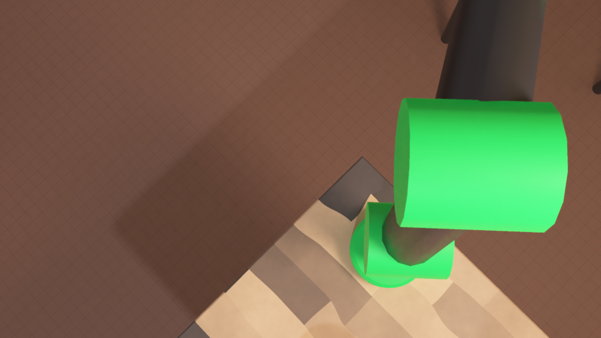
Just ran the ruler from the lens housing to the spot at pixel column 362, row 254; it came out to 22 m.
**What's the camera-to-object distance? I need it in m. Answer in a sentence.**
I think there's been a mix-up: it looks like 0.727 m, not 22 m.

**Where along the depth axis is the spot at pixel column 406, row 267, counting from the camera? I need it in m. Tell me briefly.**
Roughly 0.556 m from the viewpoint.

